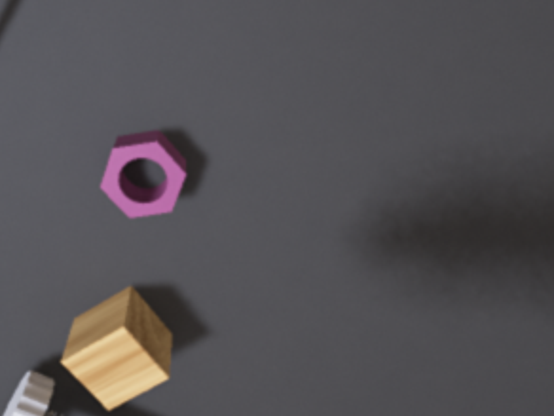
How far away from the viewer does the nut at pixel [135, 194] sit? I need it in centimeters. 21.4 cm
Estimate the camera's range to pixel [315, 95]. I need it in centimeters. 21.5 cm
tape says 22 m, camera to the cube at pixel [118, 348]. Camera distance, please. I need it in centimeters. Roughly 21.5 cm. The 22 m figure must have the wrong number or unit.
